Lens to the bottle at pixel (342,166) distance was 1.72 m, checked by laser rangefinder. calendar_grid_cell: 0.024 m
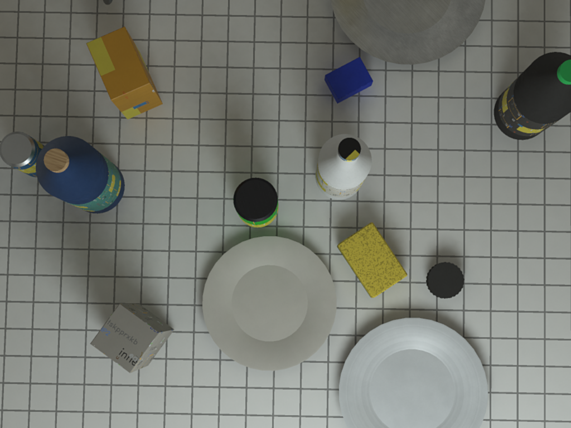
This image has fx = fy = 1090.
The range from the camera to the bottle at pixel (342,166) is 1.72 m.
